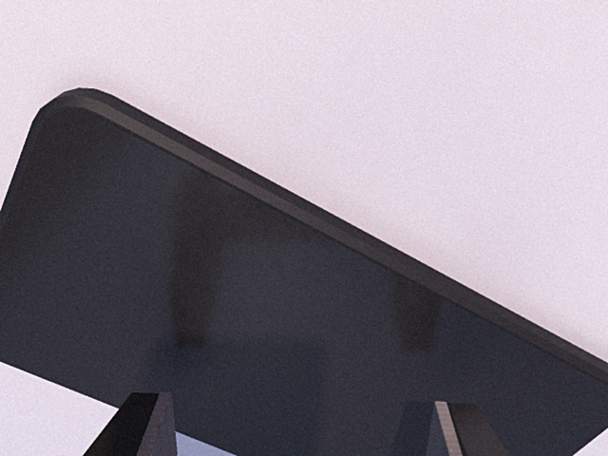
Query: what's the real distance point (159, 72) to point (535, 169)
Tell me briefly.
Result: My estimate is 7.3 centimeters.
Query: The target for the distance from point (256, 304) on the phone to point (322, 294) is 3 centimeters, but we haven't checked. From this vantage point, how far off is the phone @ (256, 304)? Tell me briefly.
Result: Close to 11.2 centimeters.
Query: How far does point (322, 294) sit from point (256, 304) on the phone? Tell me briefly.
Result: About 1.4 centimeters.
